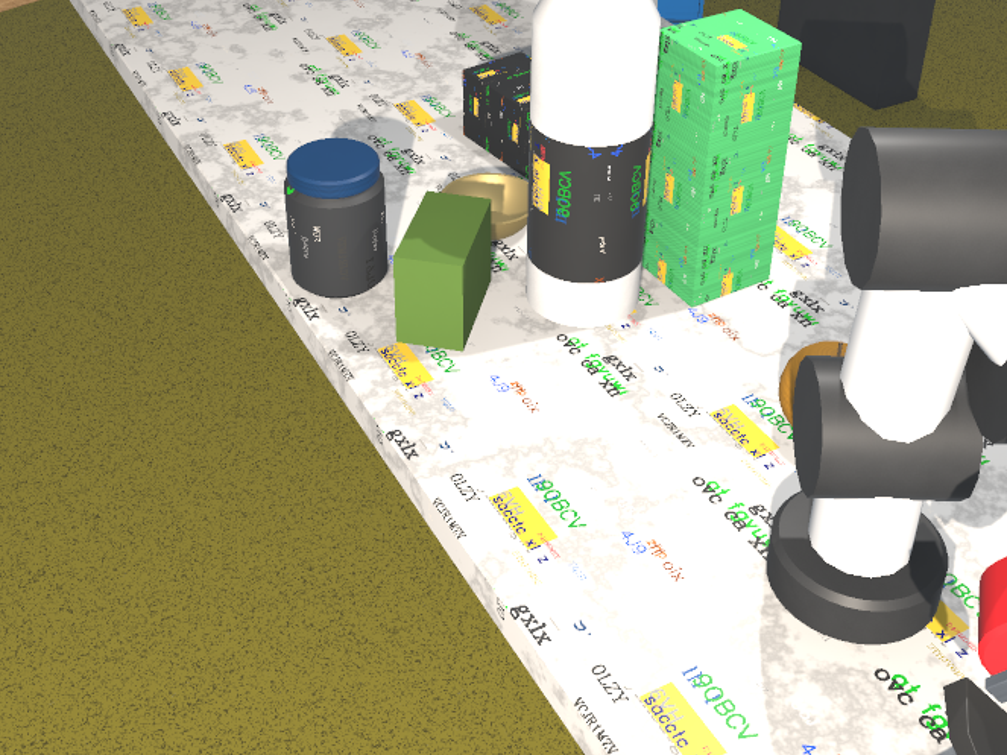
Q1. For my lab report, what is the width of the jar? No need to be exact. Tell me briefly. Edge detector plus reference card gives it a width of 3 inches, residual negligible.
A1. According to the information above, 3 inches.

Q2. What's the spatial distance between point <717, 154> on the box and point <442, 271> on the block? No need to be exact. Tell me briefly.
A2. 9 inches

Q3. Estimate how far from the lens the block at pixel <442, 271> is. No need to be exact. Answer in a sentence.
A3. The depth is 40 inches.

